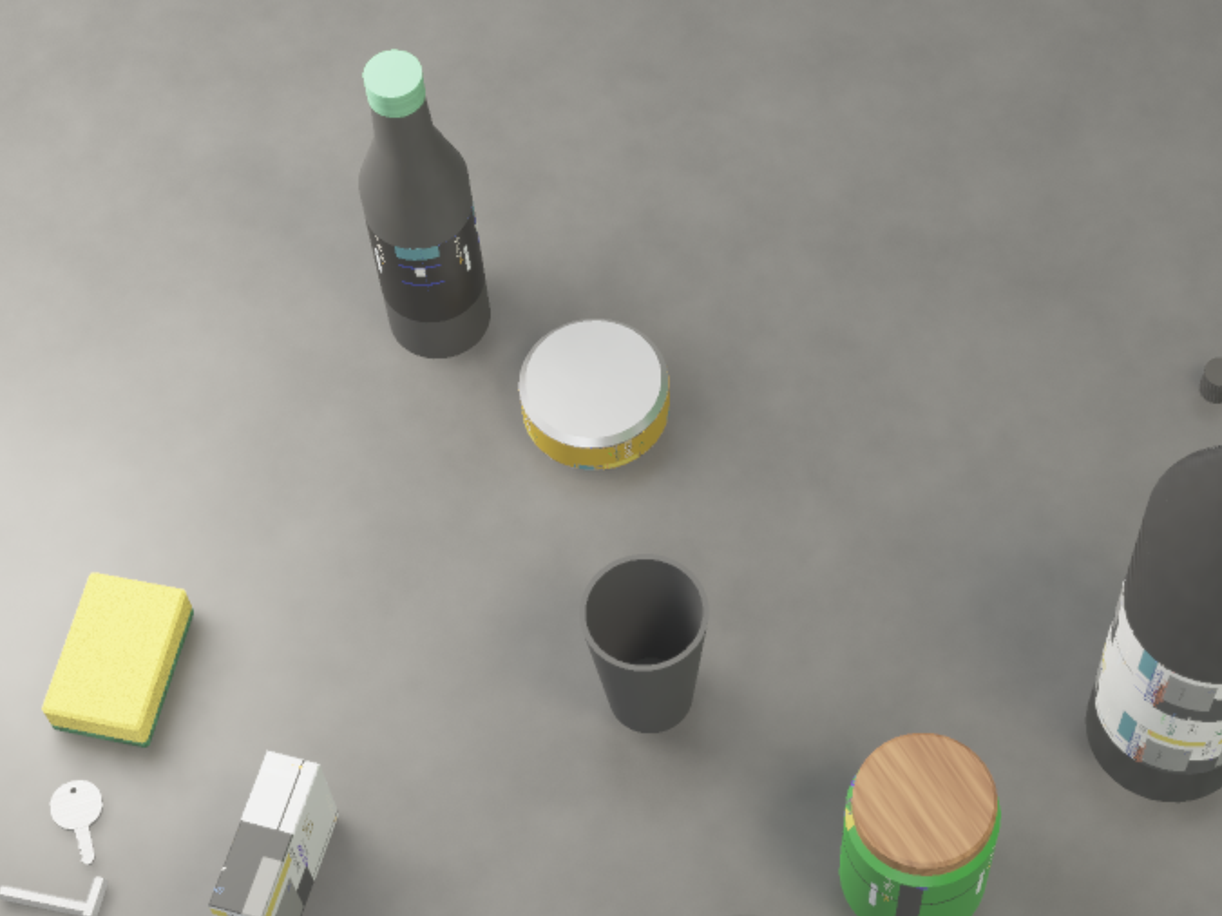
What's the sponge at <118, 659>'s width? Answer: 6 centimeters
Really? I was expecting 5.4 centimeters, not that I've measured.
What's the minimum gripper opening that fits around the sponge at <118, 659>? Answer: 6 centimeters
